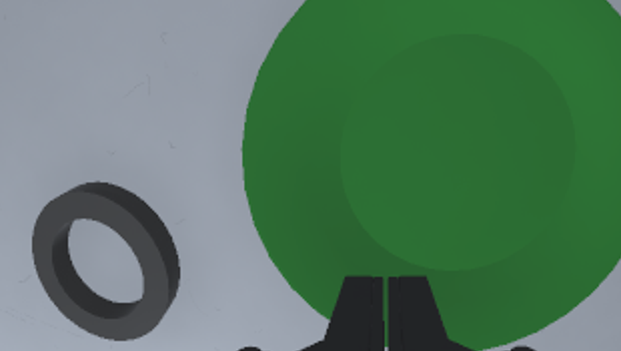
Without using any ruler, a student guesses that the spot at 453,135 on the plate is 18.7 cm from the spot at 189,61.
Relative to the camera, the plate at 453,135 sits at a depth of 27.7 cm.
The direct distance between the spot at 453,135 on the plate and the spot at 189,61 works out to 17.1 cm.
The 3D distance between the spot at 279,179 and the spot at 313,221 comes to 3.4 cm.
